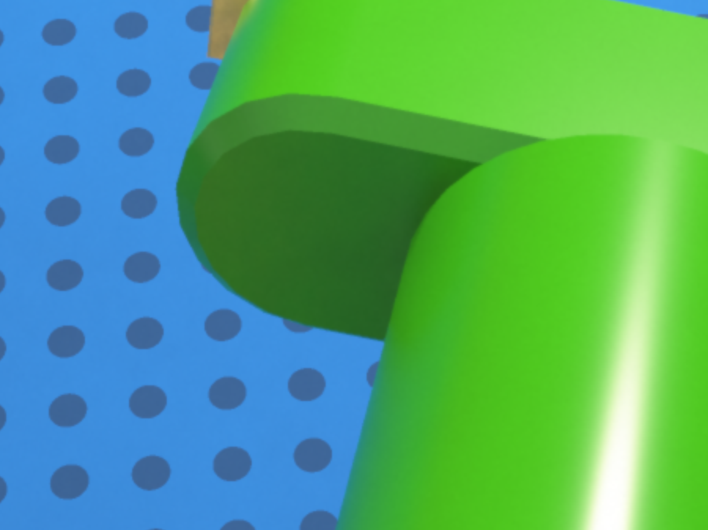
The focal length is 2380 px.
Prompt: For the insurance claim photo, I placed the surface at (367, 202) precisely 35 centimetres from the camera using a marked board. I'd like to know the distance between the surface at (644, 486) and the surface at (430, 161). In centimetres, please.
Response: 8

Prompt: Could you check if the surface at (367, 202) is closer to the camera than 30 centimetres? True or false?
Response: False

